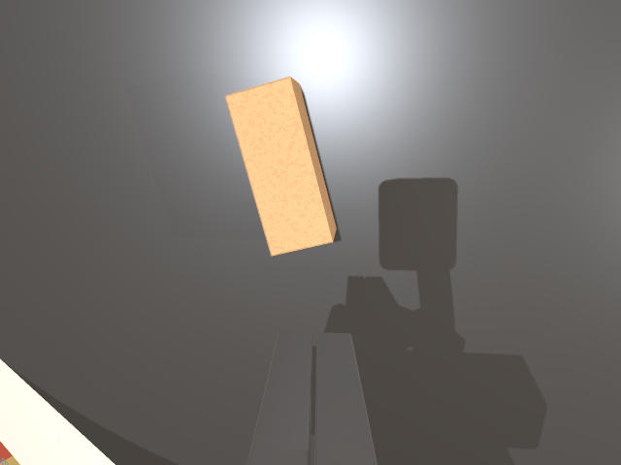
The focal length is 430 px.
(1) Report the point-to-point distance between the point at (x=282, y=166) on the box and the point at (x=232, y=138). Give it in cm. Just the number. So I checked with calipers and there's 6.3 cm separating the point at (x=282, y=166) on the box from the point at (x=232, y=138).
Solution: 6.3
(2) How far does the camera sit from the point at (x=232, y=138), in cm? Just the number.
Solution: 30.6
